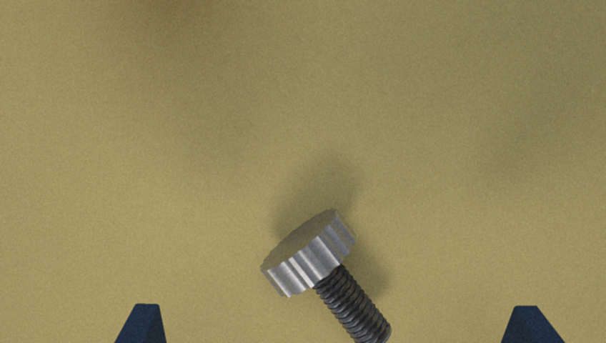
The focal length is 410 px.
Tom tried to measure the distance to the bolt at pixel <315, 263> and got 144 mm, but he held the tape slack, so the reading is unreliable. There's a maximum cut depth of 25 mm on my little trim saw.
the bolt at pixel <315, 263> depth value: 142 mm.
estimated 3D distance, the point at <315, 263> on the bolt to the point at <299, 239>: 17 mm.
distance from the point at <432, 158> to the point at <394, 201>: 25 mm.
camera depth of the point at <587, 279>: 179 mm.
